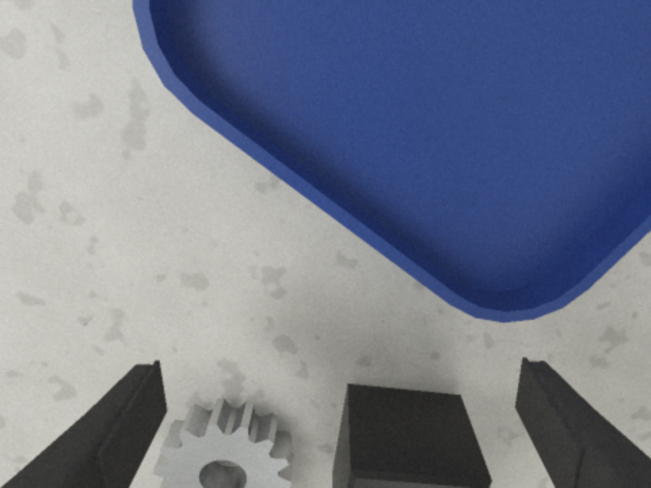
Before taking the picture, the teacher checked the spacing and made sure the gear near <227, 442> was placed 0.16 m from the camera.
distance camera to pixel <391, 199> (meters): 0.139
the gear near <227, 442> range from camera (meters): 0.16
